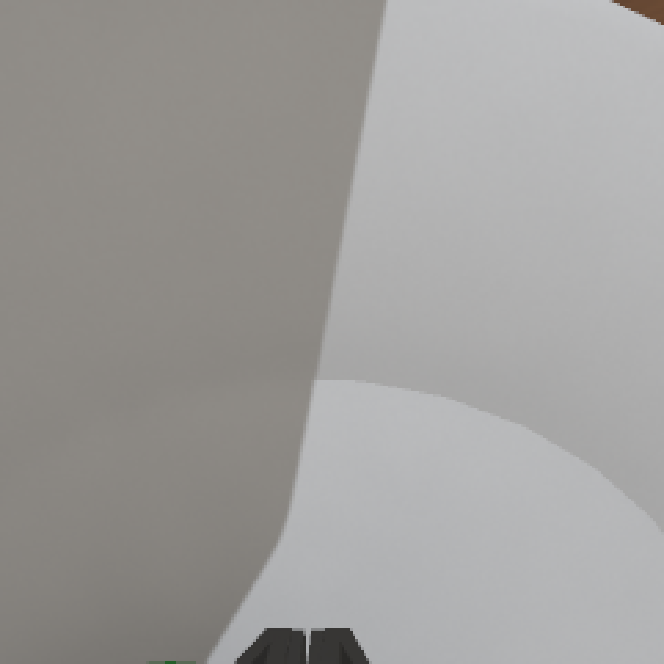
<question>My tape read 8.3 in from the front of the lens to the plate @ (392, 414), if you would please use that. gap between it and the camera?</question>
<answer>8.3 in.</answer>
